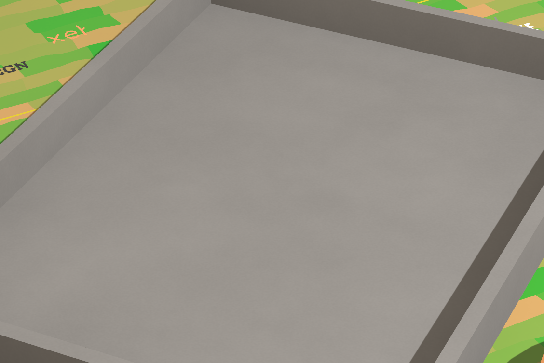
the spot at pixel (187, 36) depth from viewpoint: 75 cm
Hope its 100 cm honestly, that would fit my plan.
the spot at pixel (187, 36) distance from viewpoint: 75 cm
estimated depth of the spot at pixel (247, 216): 64.6 cm
